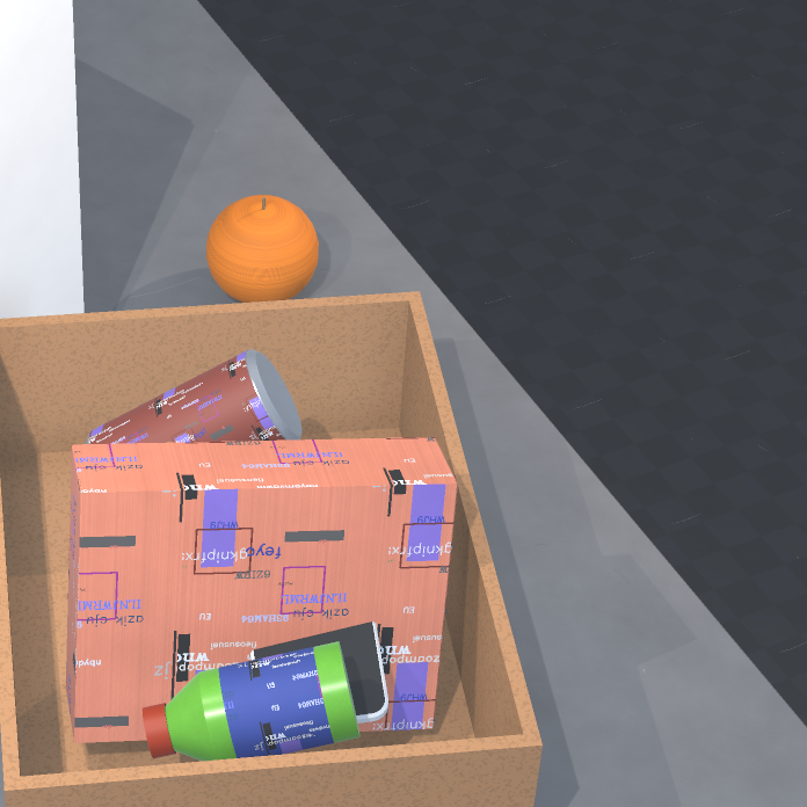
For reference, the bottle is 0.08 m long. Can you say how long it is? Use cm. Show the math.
True span = 8.0 cm (your figure)
There's nothing to calculate: the length is 8.0 cm.
